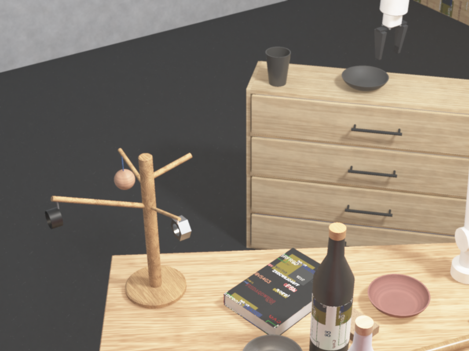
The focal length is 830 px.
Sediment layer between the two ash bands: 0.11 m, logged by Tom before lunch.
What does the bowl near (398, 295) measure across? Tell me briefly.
Just about 0.13 m.
